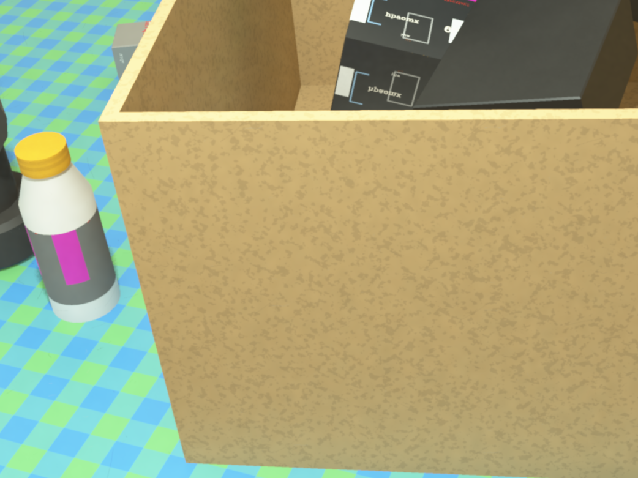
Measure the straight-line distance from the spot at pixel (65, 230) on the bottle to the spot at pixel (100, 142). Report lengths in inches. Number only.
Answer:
8.7
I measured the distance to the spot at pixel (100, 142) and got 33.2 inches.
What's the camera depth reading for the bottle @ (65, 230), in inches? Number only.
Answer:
25.1
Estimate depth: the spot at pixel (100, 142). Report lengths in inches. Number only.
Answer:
33.2
